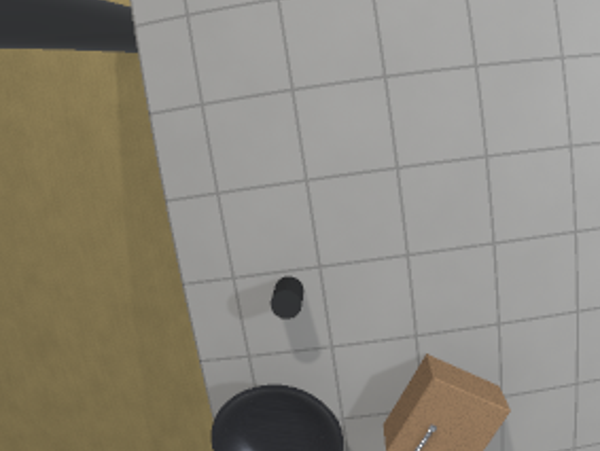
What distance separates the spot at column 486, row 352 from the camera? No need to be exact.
0.42 metres

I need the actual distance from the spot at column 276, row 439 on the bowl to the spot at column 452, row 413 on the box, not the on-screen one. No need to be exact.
0.13 metres

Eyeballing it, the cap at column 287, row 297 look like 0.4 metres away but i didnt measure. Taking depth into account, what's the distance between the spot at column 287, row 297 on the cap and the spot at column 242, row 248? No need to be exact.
0.05 metres

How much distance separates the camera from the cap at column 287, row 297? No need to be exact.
0.39 metres

